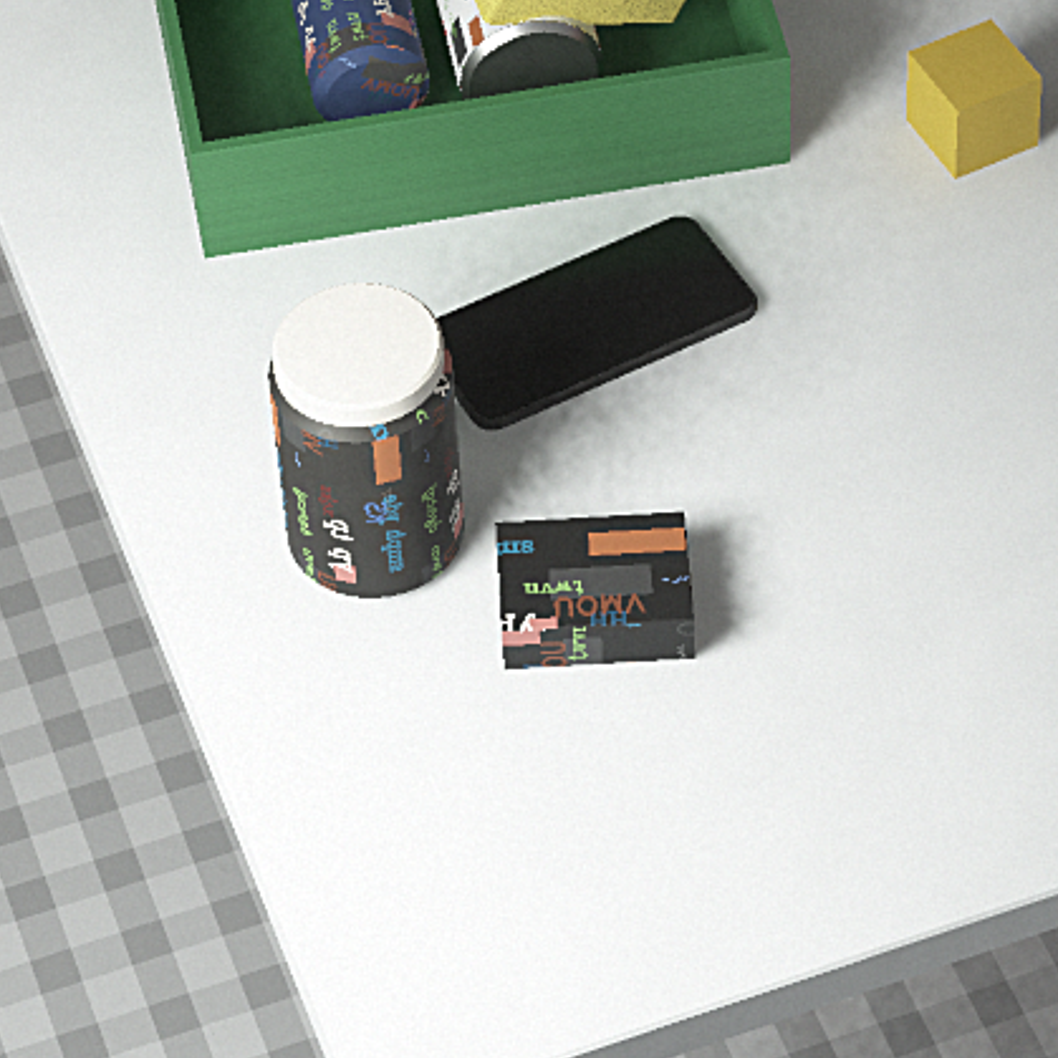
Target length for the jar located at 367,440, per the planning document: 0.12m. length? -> 0.15m
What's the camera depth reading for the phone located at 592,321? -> 2.25m
